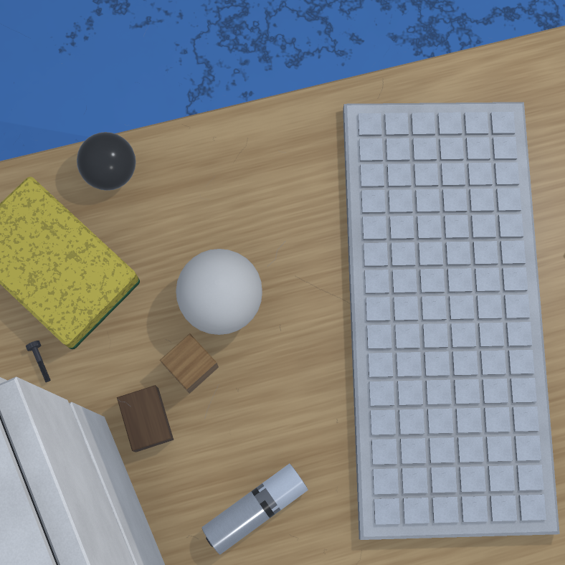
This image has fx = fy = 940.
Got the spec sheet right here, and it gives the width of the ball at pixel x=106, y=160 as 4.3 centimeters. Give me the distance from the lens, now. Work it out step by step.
Real size ≈ 4.3 cm (your figure)
Opposite edges: (85, 140), (127, 181)
Size in the image = √((127 − 85)² + (181 − 140)²) = 59 px
Depth = focal length × real size / size in the image = 940 × 4.3 / 59 = 68.5 cm
